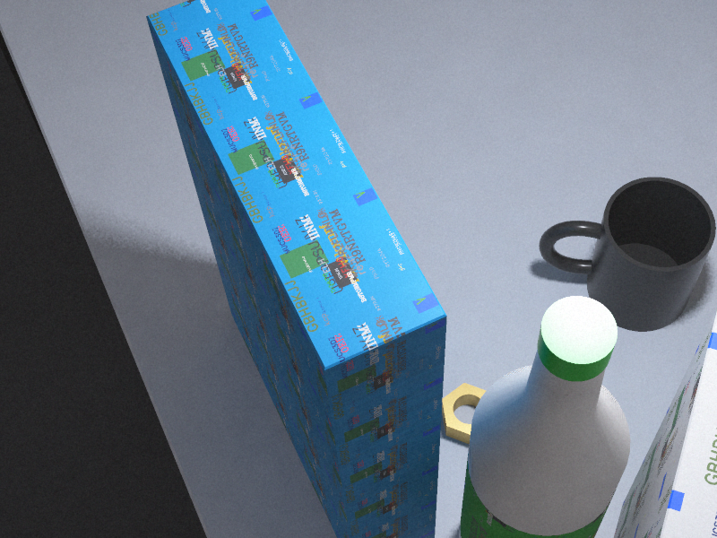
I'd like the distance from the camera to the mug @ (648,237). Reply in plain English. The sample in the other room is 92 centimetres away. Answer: Looks like 82.7 centimetres.
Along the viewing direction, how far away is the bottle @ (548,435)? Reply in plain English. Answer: Close to 53 centimetres.
